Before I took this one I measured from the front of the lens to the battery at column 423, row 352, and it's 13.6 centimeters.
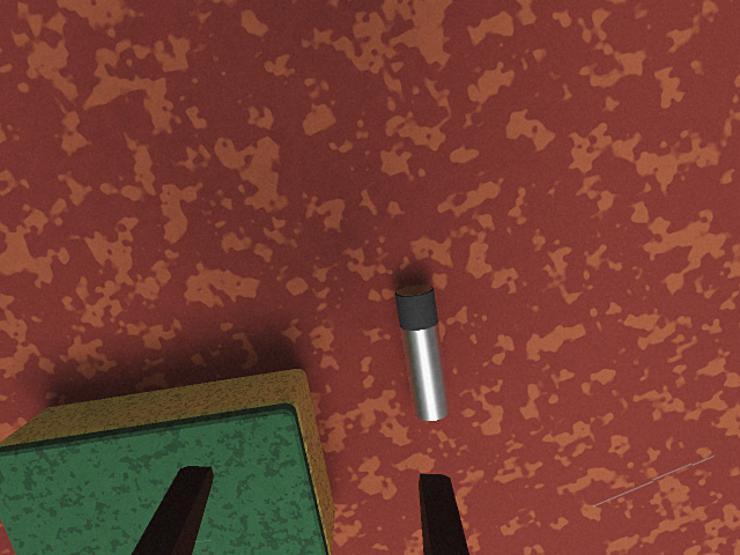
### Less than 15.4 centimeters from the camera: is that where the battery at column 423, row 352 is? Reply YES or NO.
YES

